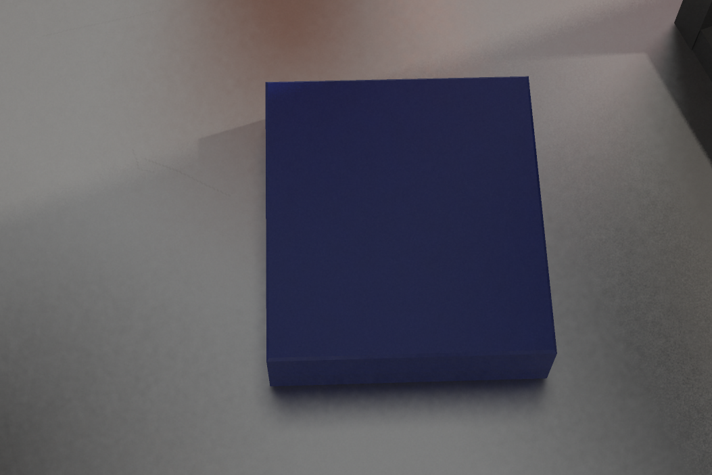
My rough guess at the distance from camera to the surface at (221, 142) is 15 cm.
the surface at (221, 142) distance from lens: 42 cm
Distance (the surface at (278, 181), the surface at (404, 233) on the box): 4 cm
